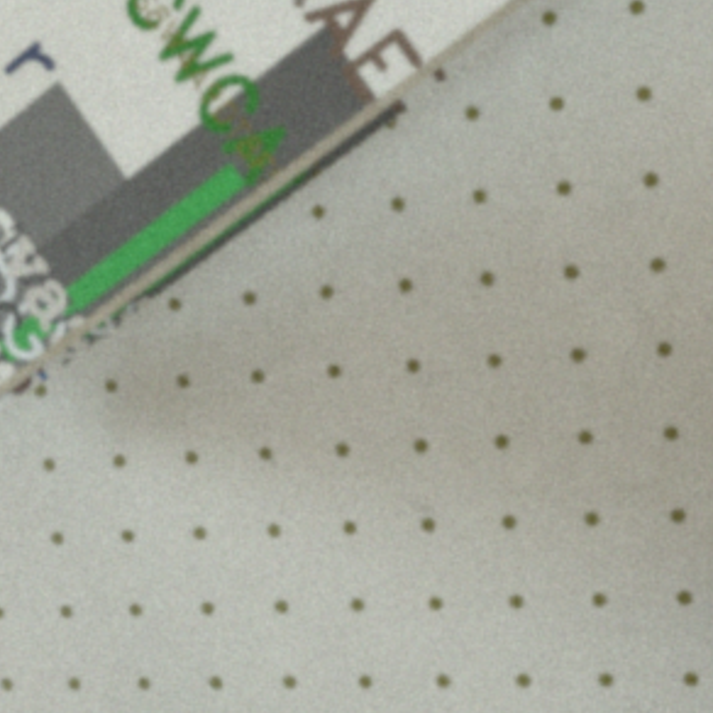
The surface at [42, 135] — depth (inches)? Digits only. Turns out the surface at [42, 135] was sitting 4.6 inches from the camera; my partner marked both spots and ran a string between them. 4.6
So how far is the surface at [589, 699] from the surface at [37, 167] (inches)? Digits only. 3.3
